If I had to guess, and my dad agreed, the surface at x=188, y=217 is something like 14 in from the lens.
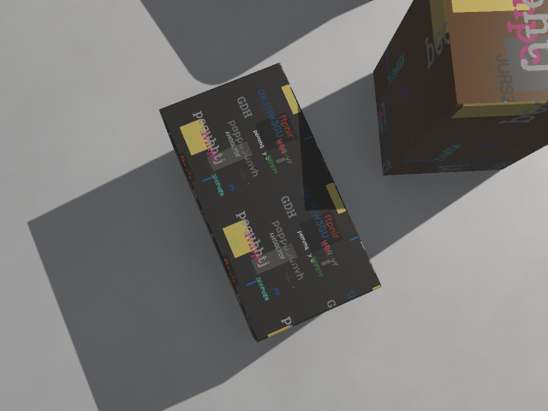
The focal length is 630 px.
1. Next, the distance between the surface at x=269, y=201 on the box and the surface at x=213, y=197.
Around 1.1 in.
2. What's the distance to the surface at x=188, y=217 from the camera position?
Around 15 in.
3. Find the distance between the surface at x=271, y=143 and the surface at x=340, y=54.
Around 4.8 in.
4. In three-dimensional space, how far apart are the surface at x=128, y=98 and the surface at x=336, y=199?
Around 6.3 in.
